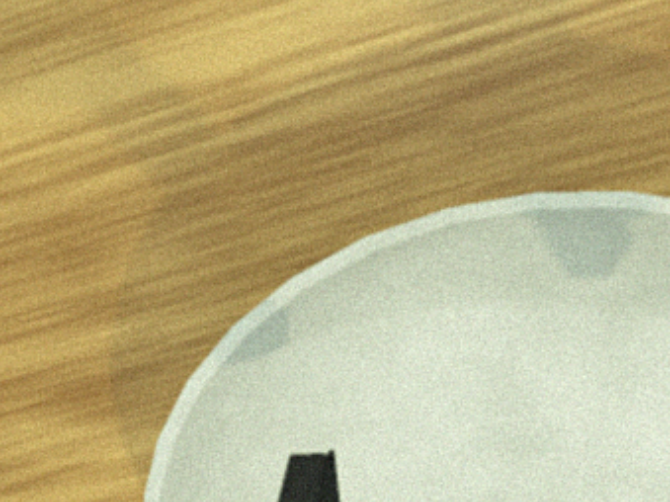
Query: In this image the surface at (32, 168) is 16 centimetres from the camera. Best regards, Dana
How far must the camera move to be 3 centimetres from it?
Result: 13 centimetres
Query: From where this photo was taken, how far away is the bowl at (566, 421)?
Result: 17 centimetres
